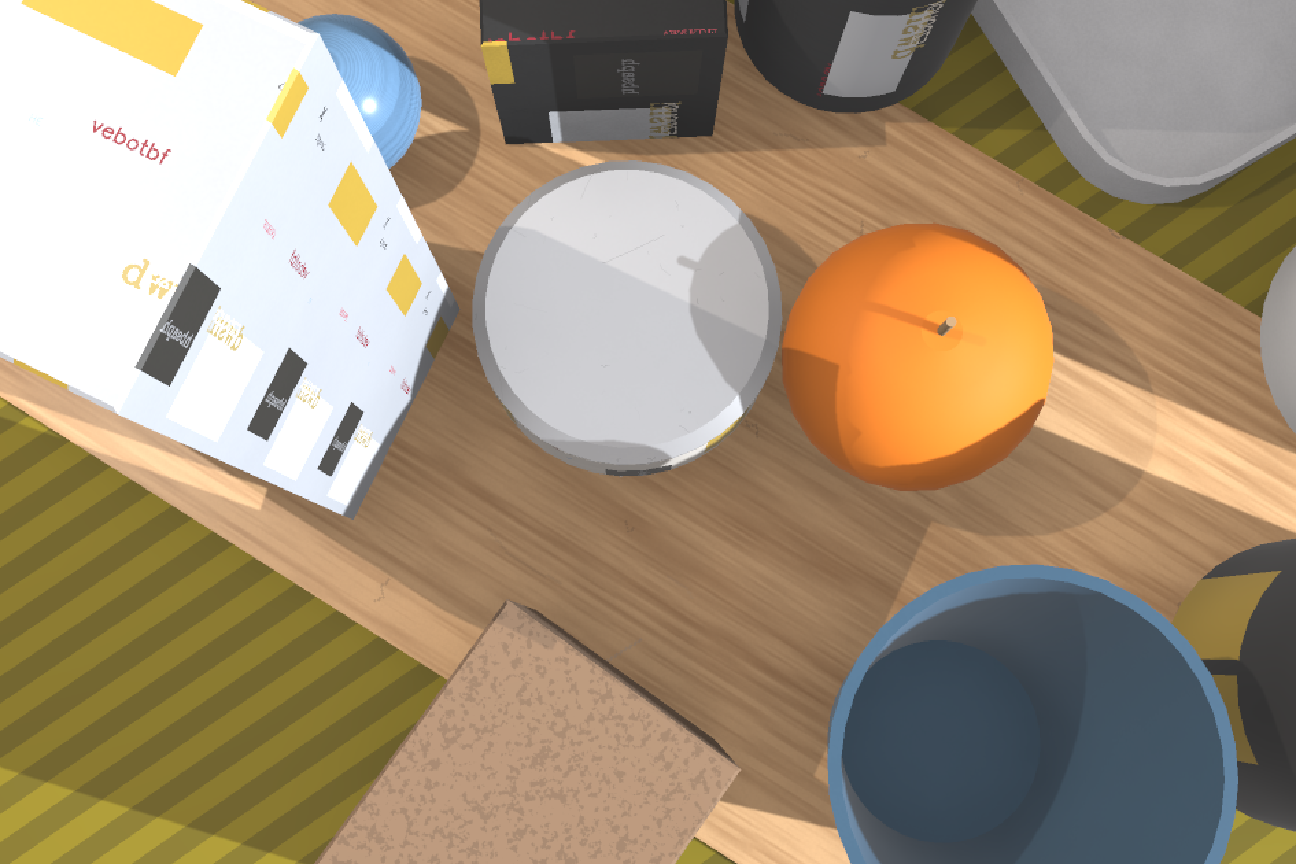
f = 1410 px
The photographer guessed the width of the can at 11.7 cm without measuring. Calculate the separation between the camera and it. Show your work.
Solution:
Physical span ≈ 8.4 cm
Edge pixels: (487, 247), (762, 385)
Apparent span = sqrt((762 - 487)^2 + (385 - 247)^2) = 308 px
Depth = focal length * physical span / apparent span = 1410 * 8.4 / 308 = 38.5 cm
